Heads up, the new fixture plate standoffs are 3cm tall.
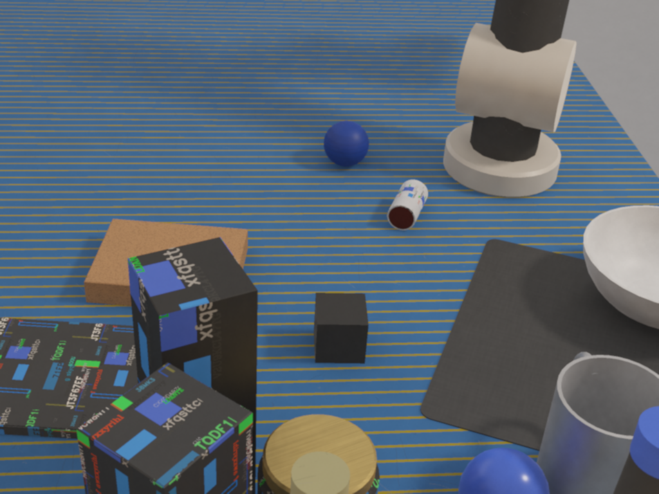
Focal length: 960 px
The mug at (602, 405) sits 79cm from the camera.
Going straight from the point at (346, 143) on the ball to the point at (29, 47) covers 58cm.
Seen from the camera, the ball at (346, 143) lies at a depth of 116cm.
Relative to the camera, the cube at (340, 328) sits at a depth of 88cm.
